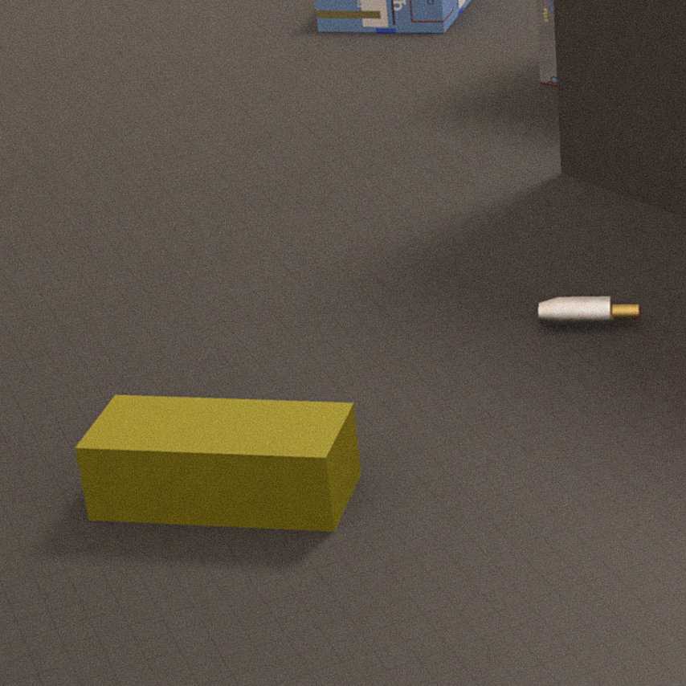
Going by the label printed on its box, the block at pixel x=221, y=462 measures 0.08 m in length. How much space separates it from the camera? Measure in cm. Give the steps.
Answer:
Actual span ≈ 8.0 cm (given)
Opposite edges: (77, 458), (360, 467)
Span in the image = √((360 − 77)² + (467 − 458)²) = 283 px
Focal length ≈ 1770 px
Distance from the camera = focal length × actual span ÷ span in the image = 1770 × 8.0 ÷ 283 = 50.0 cm
